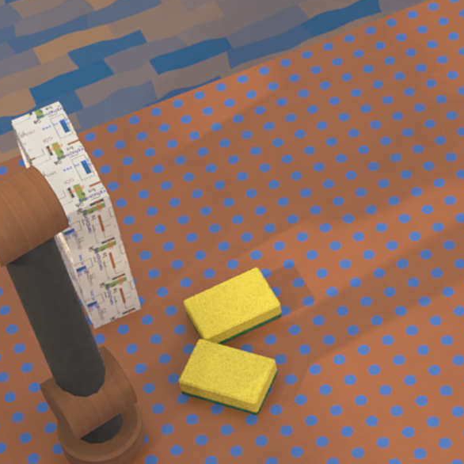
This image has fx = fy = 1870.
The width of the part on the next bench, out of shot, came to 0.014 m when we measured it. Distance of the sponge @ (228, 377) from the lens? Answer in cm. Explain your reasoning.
Real size ≈ 6.5 cm
Endpoints: (220, 404), (236, 349)
Size in the image = √((236 − 220)² + (404 − 349)²) = 57 px
Depth = focal length × real size / size in the image = 1870 × 6.5 / 57 = 213.2 cm
